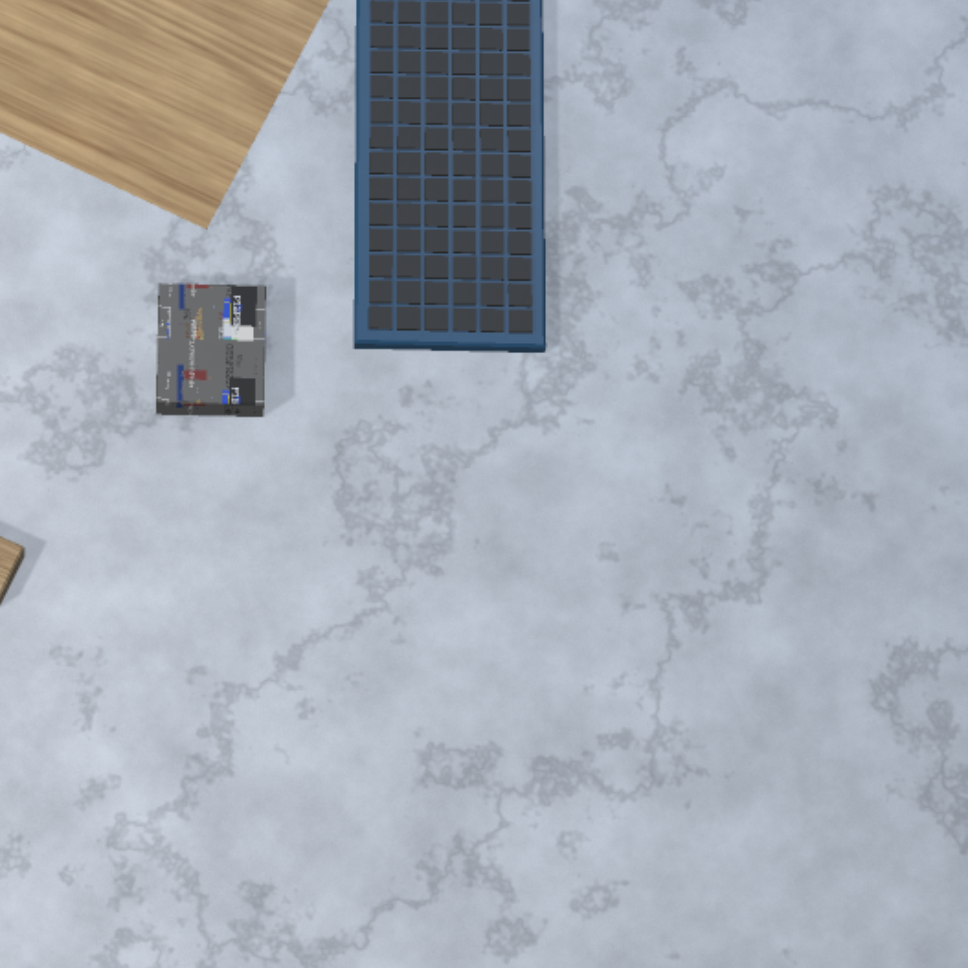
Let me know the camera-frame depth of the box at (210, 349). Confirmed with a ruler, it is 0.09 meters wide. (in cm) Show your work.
True size ≈ 9.0 cm (your figure)
Opposite edges: (159, 349), (263, 351)
Size in pixels = √((263 − 159)² + (351 − 349)²) = 104 px
Focal length ≈ 4970 px
Depth = focal length × true size ÷ size in pixels = 4970 × 9.0 ÷ 104 = 430.1 cm
